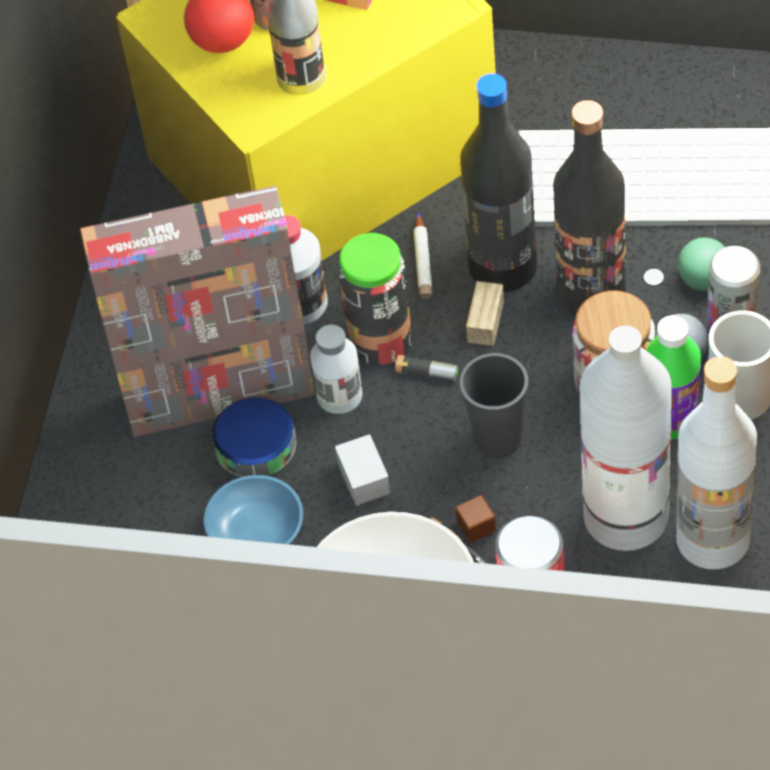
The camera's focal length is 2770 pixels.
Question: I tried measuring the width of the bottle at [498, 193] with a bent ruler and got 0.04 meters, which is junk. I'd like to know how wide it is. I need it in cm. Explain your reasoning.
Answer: Depth ≈ 290.5 cm
Edge pixels: (462, 185), (532, 180)
Size in pixels = √((532 - 462)² + (185 - 180)²) = 70 px
Real size = depth × size in pixels / focal length = 290.5 × 70 / 2770 = 7.3 cm
